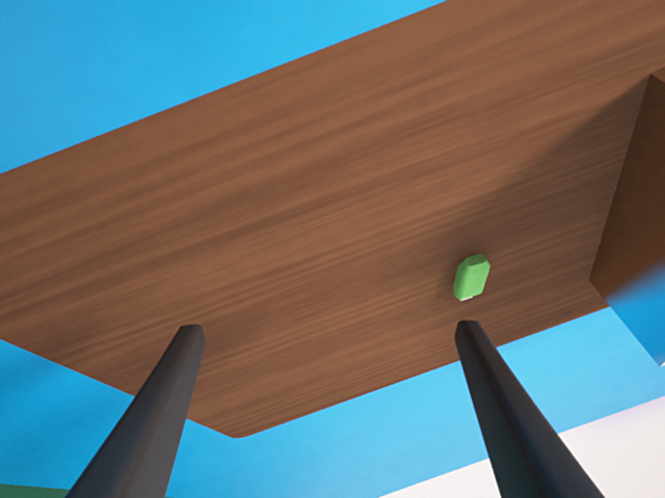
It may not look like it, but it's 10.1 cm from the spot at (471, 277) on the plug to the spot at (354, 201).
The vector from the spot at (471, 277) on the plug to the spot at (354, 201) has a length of 10.1 cm.
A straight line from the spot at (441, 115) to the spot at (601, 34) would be 6.1 cm long.
